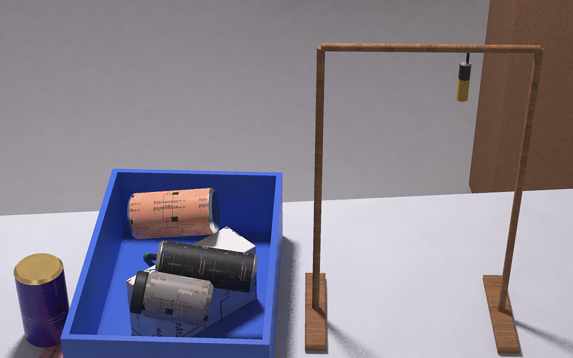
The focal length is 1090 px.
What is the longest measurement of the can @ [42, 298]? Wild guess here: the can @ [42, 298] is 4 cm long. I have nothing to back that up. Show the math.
Distance from the camera ≈ 149.7 cm
Edges: (35, 253), (51, 347)
Apparent size = √((51 - 35)² + (347 - 253)²) = 95 px
True size = distance from the camera · apparent size / focal length = 149.7 · 95 / 1090 = 13.0 cm
